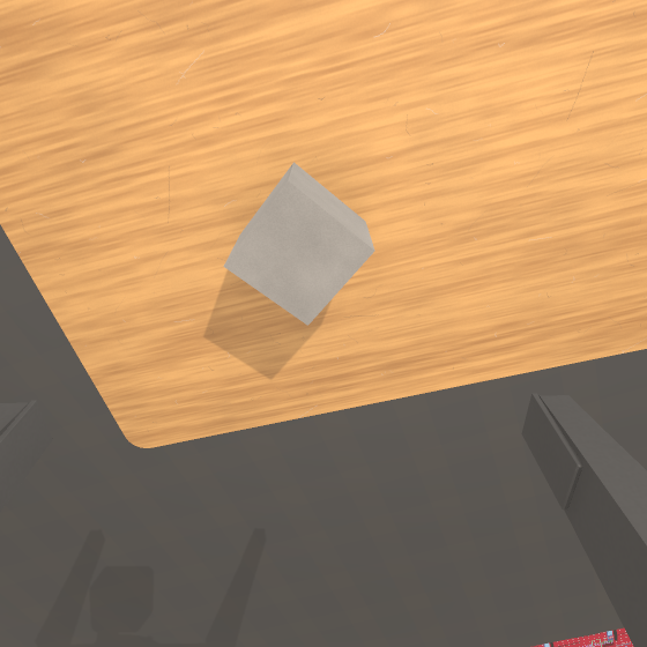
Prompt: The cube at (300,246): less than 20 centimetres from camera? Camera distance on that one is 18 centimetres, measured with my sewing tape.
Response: Yes.

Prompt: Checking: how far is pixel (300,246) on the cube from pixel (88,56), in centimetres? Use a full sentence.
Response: A string stretched from pixel (300,246) on the cube to pixel (88,56) would measure 12 centimetres.

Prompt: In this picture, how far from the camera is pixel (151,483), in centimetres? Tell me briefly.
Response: Pixel (151,483) sits 30 centimetres from the camera.

